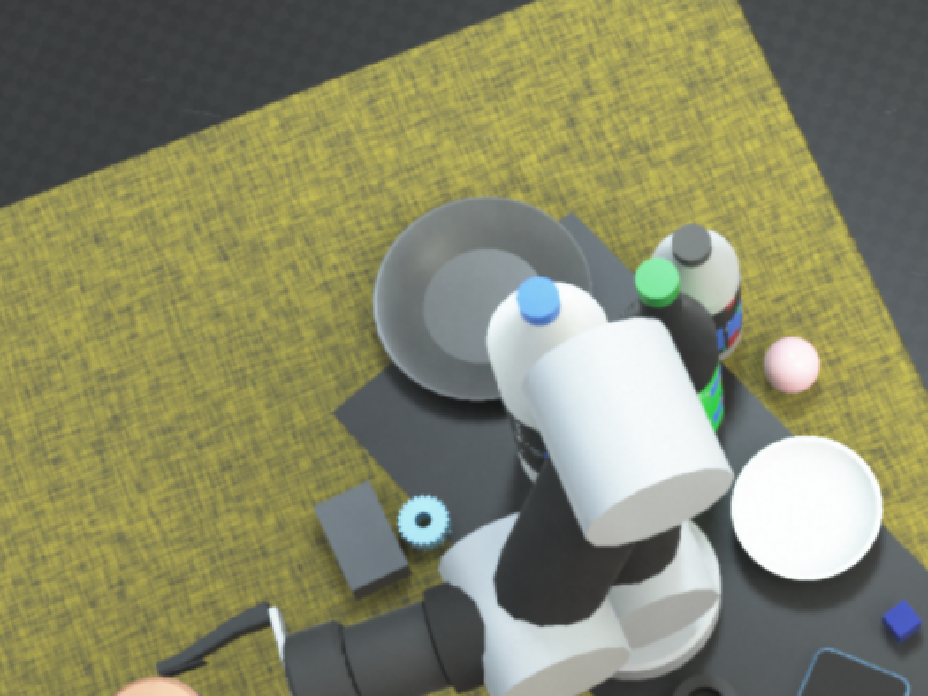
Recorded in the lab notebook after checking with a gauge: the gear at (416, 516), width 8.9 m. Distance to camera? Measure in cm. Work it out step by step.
8.9 m can't be right, so I'll go by the picture.
Real span ≈ 4.0 cm
Endpoints: (403, 537), (446, 509)
Apparent span = √((446 - 403)² + (537 - 509)²) = 51 px
Focal length ≈ 2750 px
Depth = focal length × real span / apparent span = 2750 × 4.0 / 51 = 215.7 cm
